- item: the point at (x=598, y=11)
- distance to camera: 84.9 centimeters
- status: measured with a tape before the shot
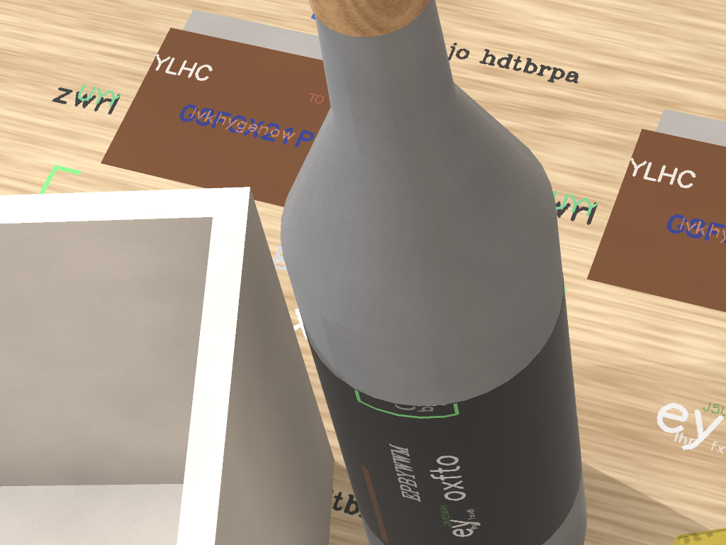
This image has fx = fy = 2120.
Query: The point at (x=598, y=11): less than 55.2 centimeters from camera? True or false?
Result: False
